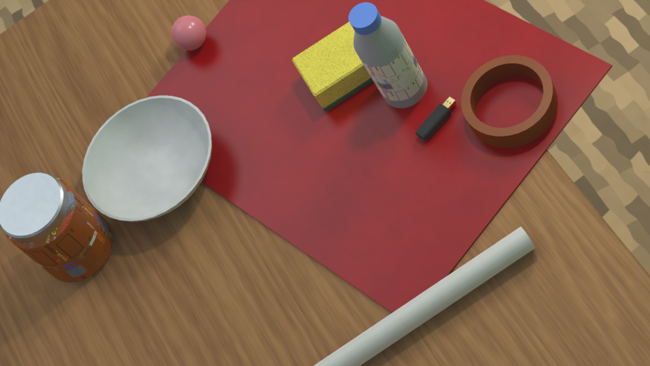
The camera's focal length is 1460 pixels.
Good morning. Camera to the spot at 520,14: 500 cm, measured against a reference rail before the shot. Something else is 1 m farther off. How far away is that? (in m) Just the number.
6

